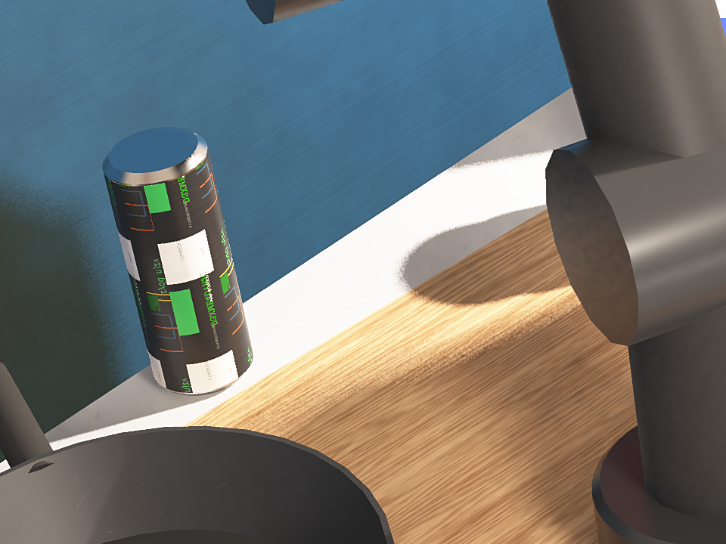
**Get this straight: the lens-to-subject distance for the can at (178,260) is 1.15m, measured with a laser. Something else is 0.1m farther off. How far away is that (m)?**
1.25

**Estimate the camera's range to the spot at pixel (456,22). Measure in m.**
1.684

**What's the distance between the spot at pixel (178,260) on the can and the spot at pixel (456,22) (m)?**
0.58

